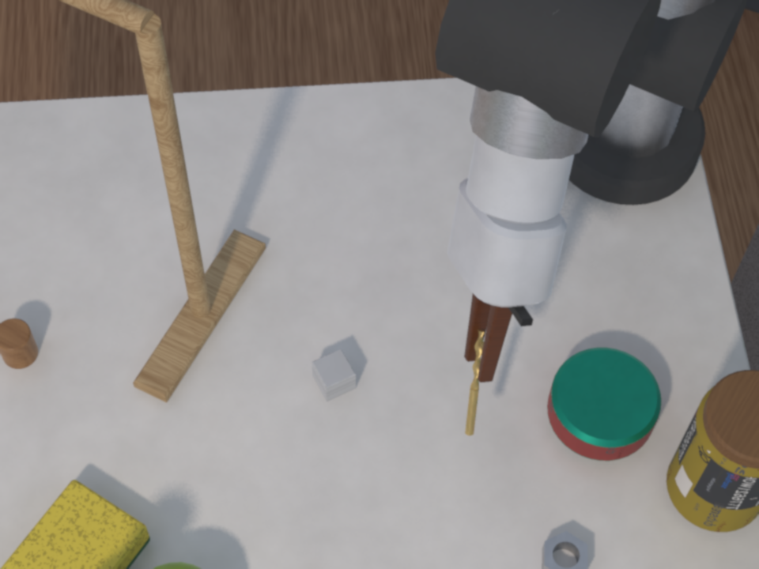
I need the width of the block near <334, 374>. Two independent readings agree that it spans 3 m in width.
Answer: 3 m can't be right. It looks like about 3 centimetres.
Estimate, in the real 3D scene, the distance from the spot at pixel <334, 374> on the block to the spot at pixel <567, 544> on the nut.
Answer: 22 centimetres
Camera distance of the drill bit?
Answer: 104.9 centimetres
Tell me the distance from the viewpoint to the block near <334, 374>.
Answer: 113 centimetres
